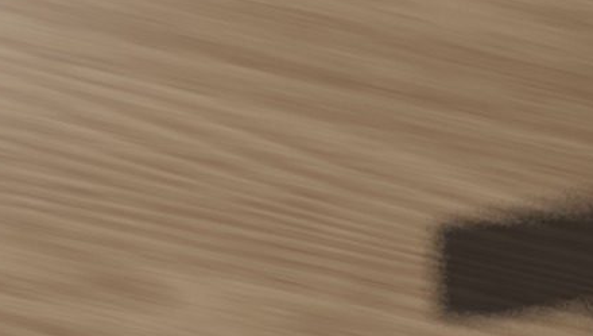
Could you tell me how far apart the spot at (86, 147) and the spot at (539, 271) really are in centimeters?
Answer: 8.8
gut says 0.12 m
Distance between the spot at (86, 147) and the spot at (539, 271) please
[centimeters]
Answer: 8.8
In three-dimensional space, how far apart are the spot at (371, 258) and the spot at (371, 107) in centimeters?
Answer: 3
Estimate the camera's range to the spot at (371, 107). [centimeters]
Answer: 14
